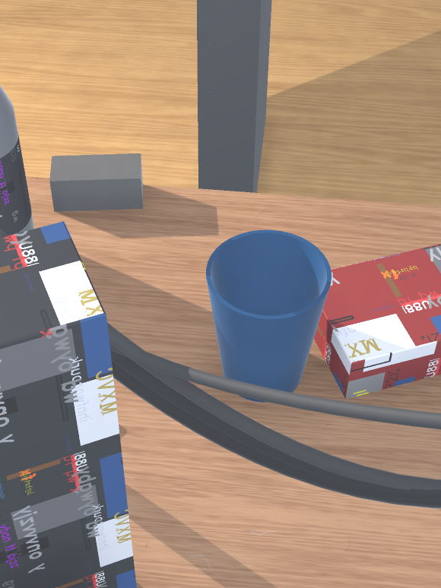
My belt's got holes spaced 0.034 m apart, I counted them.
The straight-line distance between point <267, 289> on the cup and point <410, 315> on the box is 0.104 m.
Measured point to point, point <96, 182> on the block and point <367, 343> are 0.276 m apart.
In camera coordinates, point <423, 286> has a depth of 0.752 m.
